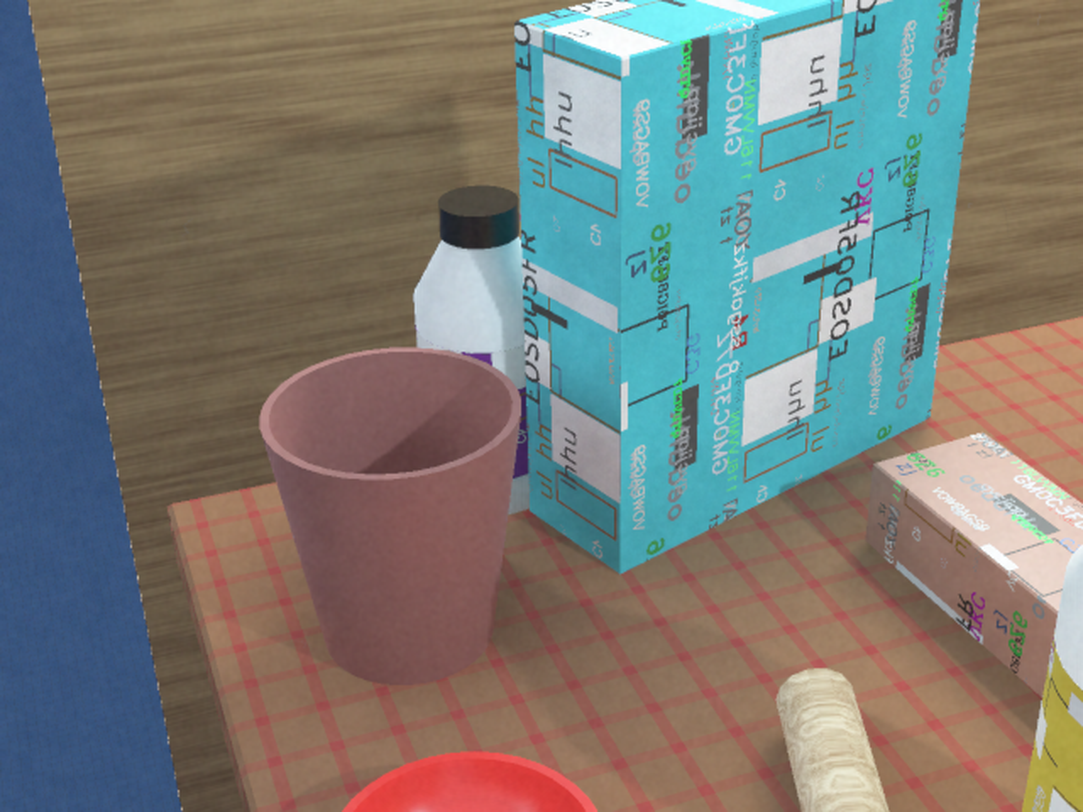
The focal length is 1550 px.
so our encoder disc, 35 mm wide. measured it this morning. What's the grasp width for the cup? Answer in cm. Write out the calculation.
Depth ≈ 50.4 cm
Edges: (297, 546), (511, 480)
Size in pixels = √((511 − 297)² + (546 − 480)²) = 224 px
Physical size = depth × size in pixels / focal length = 50.4 × 224 / 1550 = 7.3 cm
